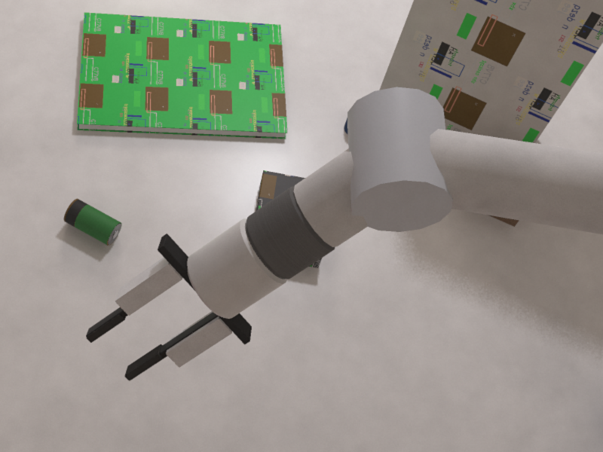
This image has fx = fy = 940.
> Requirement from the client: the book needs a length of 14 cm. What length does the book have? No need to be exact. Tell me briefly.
Estimated 22 cm.
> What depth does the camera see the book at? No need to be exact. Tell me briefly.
Close to 102 cm.
